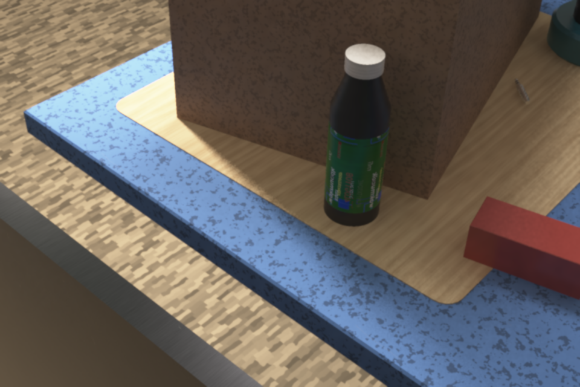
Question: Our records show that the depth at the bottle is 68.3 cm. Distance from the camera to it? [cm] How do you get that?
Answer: Distance ≈ 68.3 cm (given)
Answer: 68.3 cm
